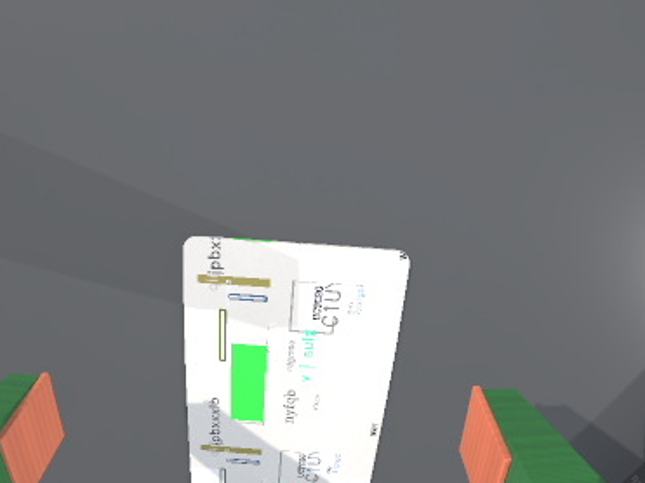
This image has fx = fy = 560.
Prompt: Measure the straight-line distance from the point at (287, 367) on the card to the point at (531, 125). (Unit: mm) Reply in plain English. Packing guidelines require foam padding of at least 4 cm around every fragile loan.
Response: 85 mm

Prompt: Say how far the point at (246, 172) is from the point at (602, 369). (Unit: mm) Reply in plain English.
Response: That's roughly 114 mm.

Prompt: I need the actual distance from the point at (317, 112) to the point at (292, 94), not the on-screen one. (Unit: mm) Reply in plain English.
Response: About 7 mm, straight-line.

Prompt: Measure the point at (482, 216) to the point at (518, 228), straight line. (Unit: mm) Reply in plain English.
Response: My estimate is 10 mm.

